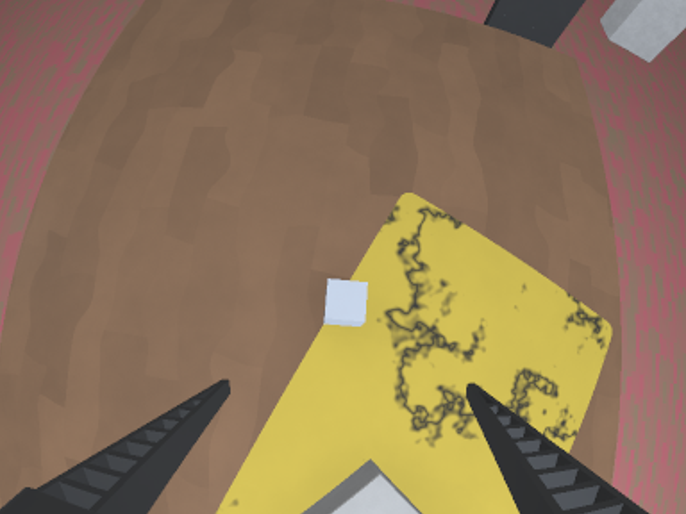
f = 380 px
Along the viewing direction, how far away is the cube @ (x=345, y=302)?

Maybe 250 millimetres.

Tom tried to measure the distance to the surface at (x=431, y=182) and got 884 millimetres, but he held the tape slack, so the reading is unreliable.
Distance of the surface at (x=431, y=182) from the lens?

That's 318 millimetres.

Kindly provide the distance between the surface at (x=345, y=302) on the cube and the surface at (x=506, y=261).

147 millimetres or so.

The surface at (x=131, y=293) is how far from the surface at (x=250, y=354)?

It comes to 111 millimetres.

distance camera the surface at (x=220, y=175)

Roughly 305 millimetres from the viewpoint.

